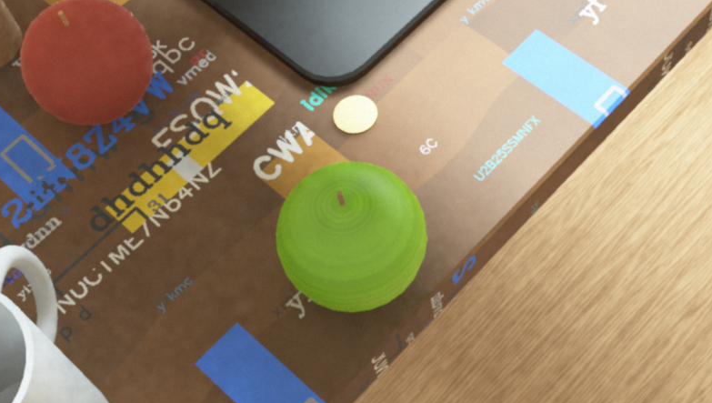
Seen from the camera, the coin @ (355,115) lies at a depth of 25 inches.
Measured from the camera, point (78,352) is 23 inches away.
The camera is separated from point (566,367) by 60 inches.
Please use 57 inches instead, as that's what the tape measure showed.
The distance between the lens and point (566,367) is 57 inches.
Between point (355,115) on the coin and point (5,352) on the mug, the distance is 8 inches.
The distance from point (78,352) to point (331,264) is 6 inches.
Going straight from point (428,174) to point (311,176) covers 3 inches.
